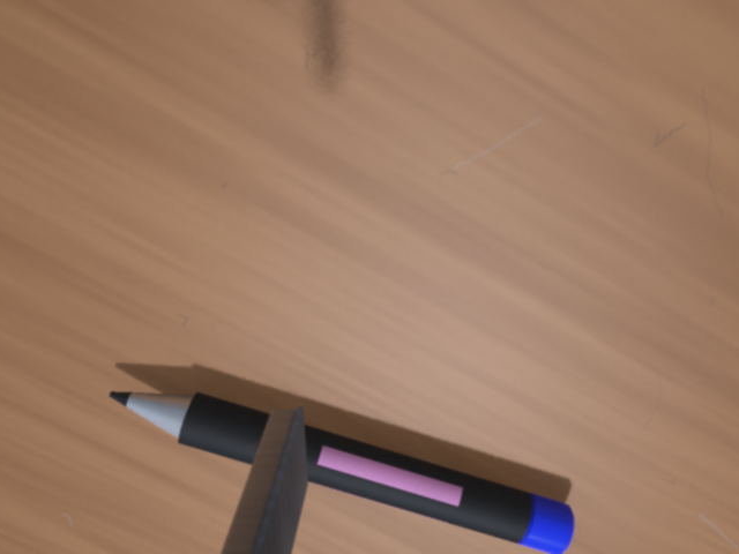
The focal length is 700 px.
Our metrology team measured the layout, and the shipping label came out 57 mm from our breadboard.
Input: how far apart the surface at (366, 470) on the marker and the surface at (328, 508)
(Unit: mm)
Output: About 31 millimetres
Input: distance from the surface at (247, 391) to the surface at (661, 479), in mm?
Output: About 117 millimetres
